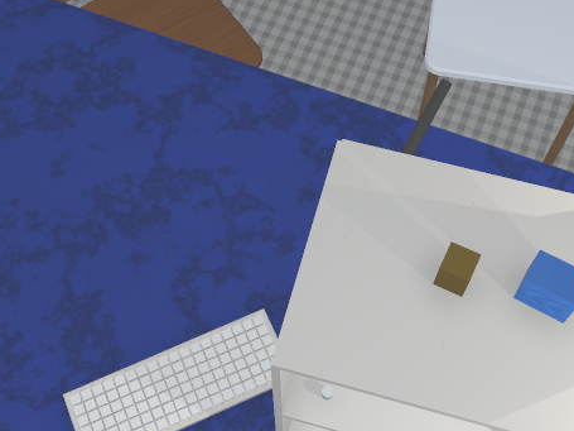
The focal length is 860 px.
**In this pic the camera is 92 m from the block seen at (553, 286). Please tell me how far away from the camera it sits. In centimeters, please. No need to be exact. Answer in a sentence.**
Roughly 92cm. The 92 m figure must have the wrong number or unit.

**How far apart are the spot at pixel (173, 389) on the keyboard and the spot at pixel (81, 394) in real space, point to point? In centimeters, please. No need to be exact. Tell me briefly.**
Just about 15cm.

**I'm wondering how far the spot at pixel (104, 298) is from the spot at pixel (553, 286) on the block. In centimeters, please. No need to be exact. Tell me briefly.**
I get 82cm.

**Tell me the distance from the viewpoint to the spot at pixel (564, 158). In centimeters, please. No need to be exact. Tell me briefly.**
That's 256cm.

